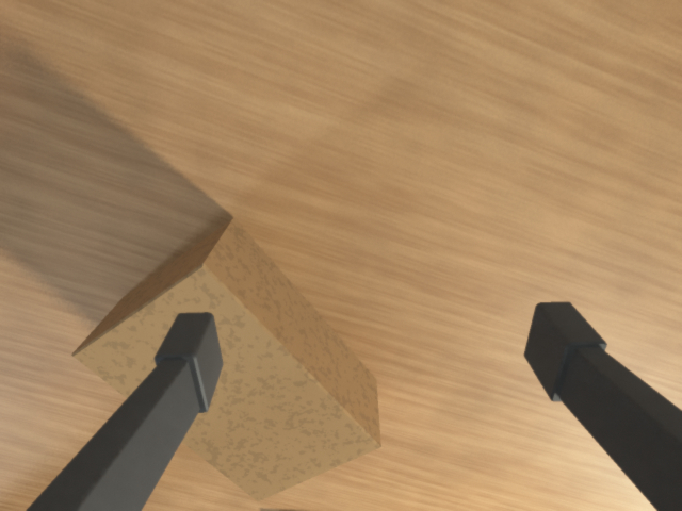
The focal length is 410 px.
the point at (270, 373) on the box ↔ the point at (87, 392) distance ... 13 cm
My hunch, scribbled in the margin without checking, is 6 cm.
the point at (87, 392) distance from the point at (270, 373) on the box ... 13 cm
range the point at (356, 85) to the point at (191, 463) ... 23 cm
